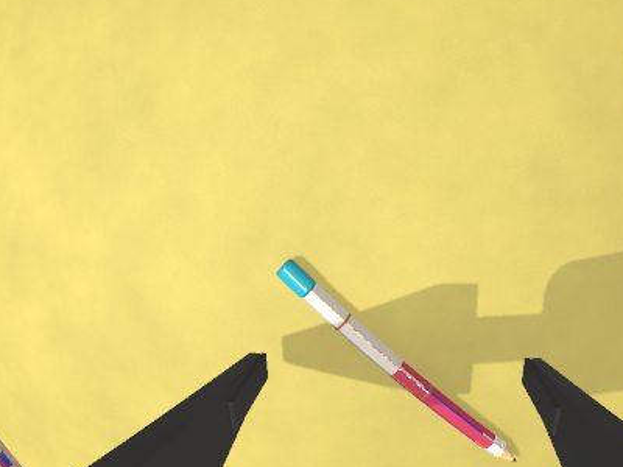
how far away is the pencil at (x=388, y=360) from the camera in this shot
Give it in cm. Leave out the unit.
16

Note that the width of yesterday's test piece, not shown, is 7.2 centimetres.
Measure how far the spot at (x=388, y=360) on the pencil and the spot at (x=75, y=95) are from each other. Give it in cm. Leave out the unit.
17.5

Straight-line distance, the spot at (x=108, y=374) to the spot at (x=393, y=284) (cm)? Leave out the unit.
14.6

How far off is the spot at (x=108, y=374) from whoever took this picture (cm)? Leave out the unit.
19.2

